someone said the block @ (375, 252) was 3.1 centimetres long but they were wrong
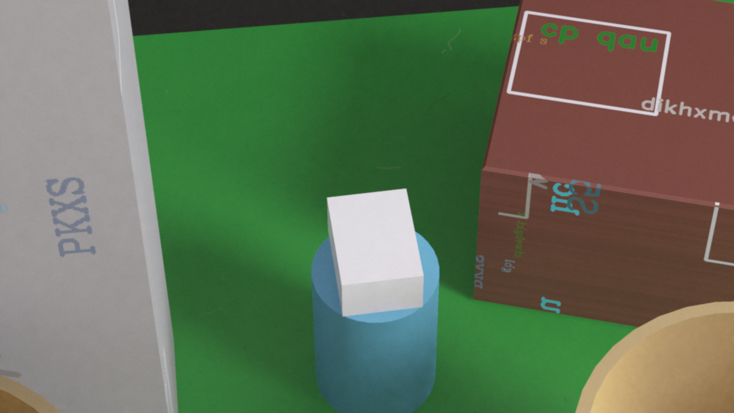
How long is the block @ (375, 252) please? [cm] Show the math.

Depth: about 49.2 cm
Opposite edges: (365, 193), (385, 311)
Size in the image = sqrt((385 - 365)^2 + (311 - 193)^2) = 120 px
Focal length: about 2050 px
Real size = depth * size in the image / focal length = 49.2 * 120 / 2050 = 2.9 cm
